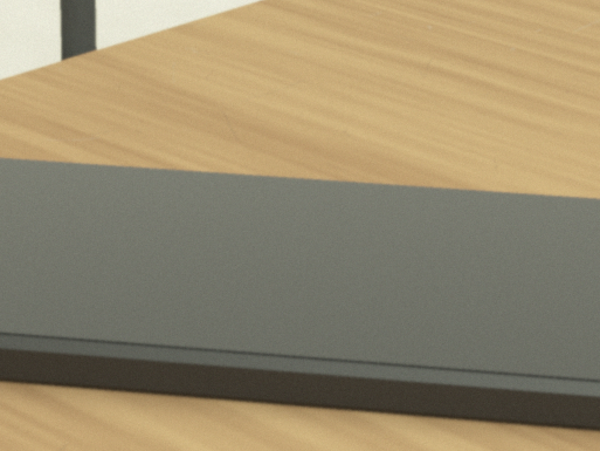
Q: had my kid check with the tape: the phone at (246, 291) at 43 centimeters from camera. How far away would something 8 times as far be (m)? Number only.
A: 3.44
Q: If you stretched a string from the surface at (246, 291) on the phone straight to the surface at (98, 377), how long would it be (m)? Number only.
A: 0.035
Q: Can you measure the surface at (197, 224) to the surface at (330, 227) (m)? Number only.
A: 0.026
